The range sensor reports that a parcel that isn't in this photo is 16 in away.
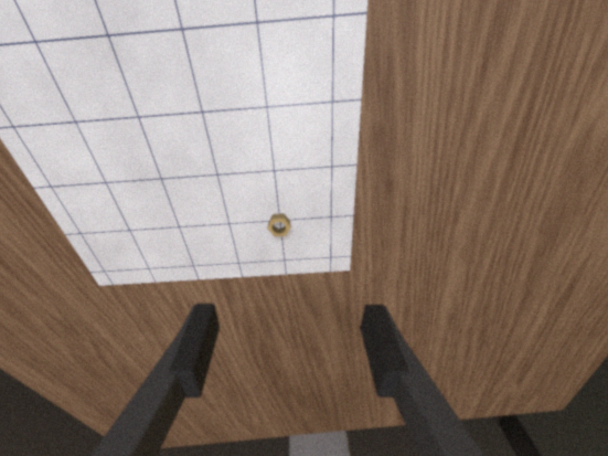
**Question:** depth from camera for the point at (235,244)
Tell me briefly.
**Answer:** Roughly 8.7 in from the viewpoint.

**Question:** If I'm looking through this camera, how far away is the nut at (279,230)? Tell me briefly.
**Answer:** Its depth is about 8.3 in.

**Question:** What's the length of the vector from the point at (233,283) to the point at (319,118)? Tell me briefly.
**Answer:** ~6.3 in

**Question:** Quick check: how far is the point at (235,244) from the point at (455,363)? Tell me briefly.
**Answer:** It comes to 12.3 in.

